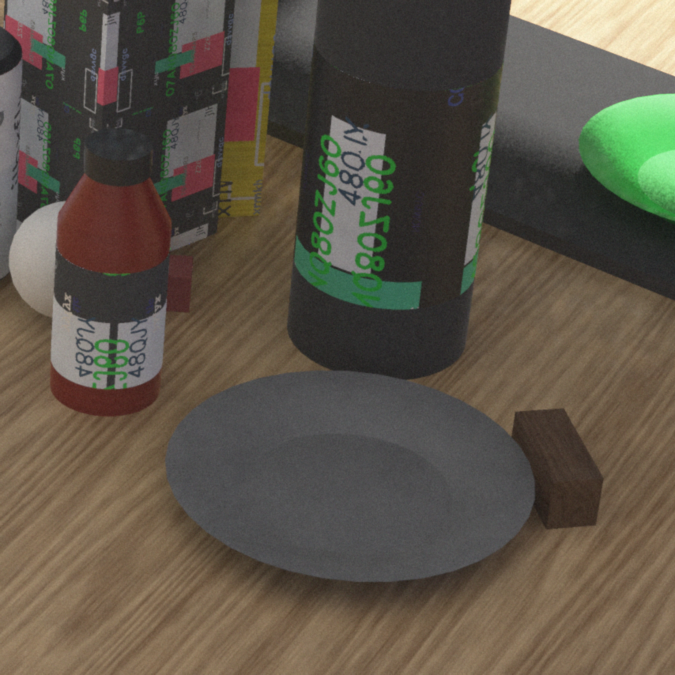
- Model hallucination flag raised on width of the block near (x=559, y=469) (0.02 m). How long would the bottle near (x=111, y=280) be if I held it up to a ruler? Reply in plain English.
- The longest visible dimension of the bottle near (x=111, y=280) is 0.13 m.
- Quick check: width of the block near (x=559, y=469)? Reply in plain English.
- Edge to edge, the block near (x=559, y=469) spans 0.03 m.
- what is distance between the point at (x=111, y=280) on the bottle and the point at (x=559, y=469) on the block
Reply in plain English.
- The Euclidean distance from the point at (x=111, y=280) on the bottle to the point at (x=559, y=469) on the block measures 0.22 m.
